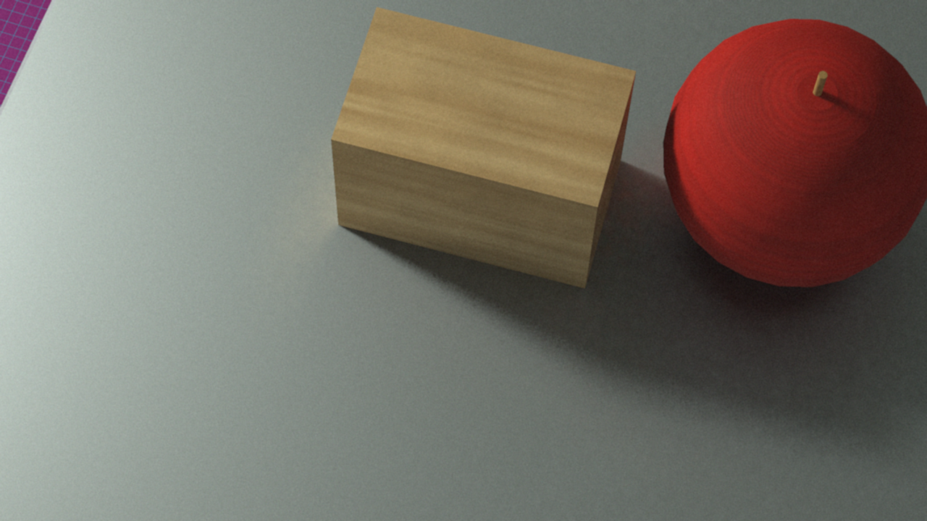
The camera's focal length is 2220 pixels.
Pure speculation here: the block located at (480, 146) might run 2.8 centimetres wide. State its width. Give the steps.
Depth ≈ 65.7 cm
Opposite edges: (341, 110), (614, 180)
Apparent span = √((614 − 341)² + (180 − 110)²) = 282 px
Physical span = depth × apparent span / focal length = 65.7 × 282 / 2220 = 8.3 cm
